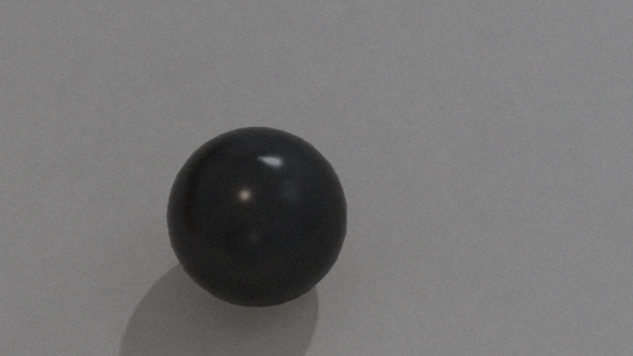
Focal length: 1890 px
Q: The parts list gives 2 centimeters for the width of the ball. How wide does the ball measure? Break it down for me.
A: Real span = 2.0 cm (given)
So the width is 2.0 cm.
